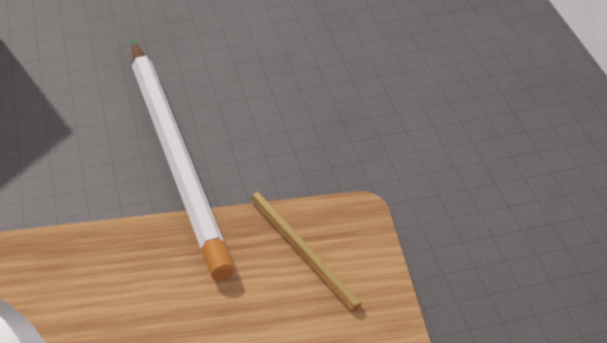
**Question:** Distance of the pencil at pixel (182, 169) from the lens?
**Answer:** Depth: 33.6 cm.

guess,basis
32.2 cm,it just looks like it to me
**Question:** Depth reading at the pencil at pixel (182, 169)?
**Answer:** Maybe 33.6 cm.

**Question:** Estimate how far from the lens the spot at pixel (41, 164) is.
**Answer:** 35 cm from the camera.

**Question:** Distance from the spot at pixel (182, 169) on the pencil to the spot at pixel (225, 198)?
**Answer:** It comes to 2 cm.

